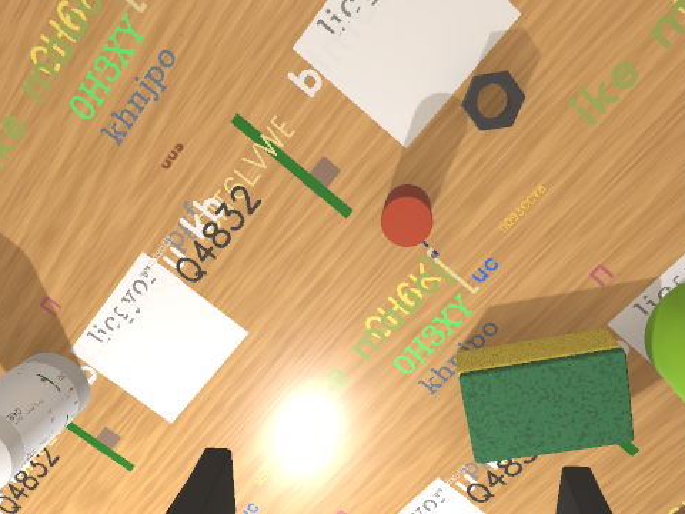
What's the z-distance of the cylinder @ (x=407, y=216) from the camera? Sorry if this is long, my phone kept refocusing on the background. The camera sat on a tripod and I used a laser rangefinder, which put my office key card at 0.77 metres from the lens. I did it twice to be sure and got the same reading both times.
0.314 metres.

